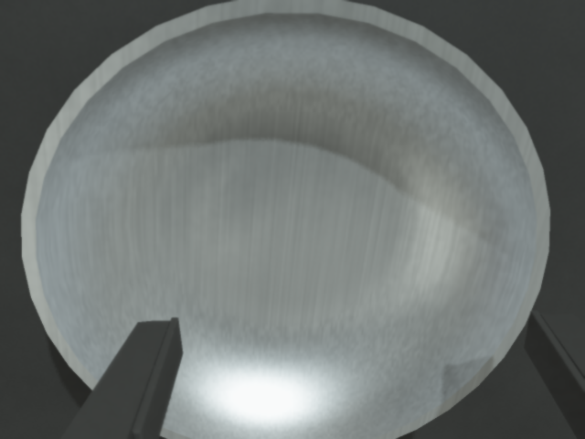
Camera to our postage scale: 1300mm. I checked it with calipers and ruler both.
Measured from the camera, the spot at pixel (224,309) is 161mm away.
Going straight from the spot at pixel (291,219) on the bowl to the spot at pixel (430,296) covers 44mm.
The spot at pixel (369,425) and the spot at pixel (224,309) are 51mm apart.
